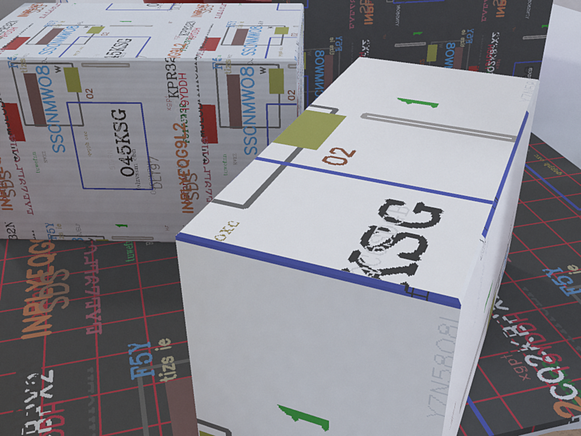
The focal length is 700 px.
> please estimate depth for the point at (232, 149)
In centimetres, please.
The point at (232, 149) is at a depth of 25.4 cm.
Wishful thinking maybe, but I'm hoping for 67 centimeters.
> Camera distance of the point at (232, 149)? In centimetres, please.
Seen from the camera, the point at (232, 149) lies at a depth of 25.4 cm.
